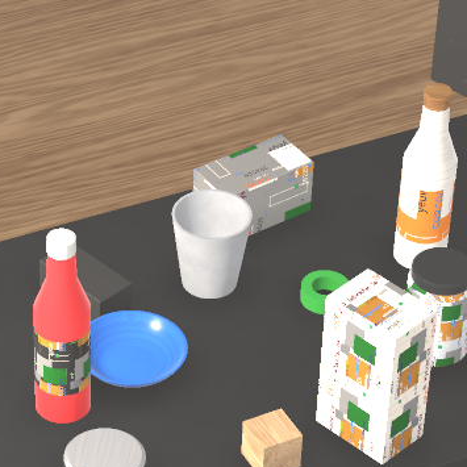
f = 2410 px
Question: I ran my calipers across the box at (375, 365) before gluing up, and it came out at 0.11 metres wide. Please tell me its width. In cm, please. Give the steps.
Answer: True size = 11.0 cm, as given
No estimate is needed, so the answer is 11.0 cm.
